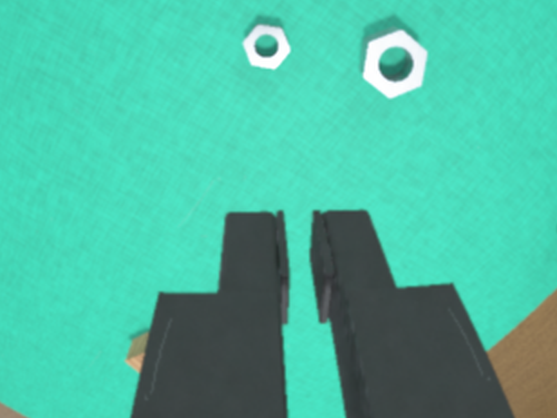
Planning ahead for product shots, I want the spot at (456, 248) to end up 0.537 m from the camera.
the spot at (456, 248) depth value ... 0.354 m.
